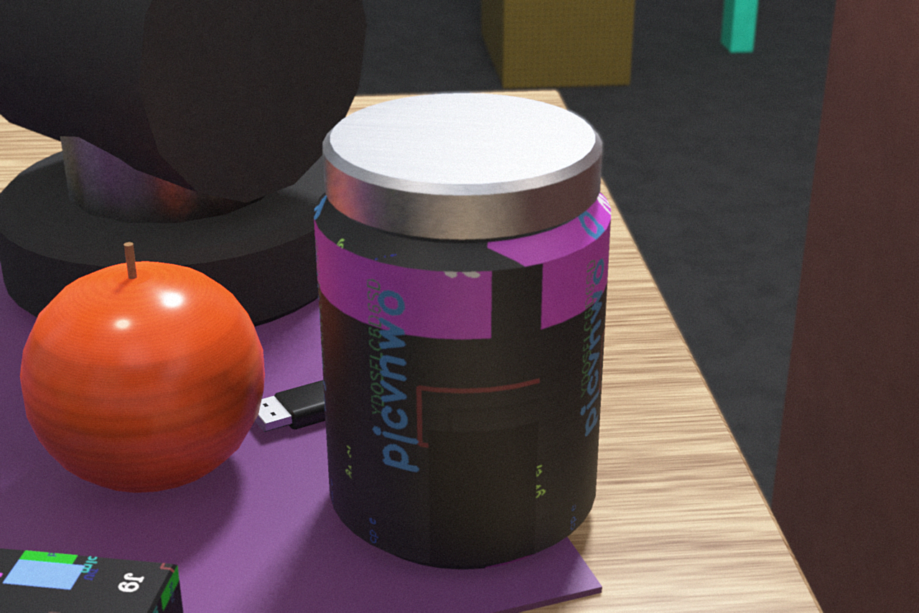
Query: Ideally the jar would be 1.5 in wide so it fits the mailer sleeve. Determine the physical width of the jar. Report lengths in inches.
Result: 2.9 in.
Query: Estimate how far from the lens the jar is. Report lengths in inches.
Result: 12.4 in.
